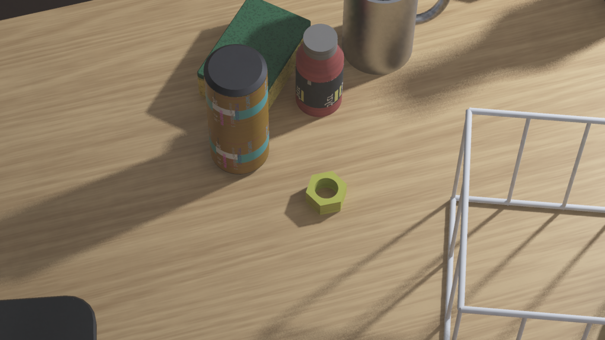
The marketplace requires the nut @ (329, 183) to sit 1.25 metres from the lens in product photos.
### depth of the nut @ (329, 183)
about 1.38 metres

